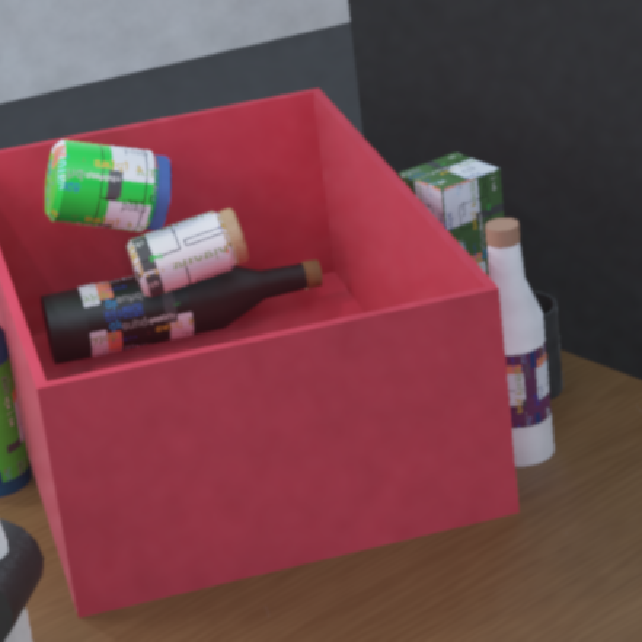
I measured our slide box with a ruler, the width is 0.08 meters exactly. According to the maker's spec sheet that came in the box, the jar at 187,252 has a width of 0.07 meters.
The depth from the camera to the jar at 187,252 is 2.46 meters.
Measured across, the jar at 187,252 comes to 0.07 meters.
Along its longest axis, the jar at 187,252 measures 0.13 meters.
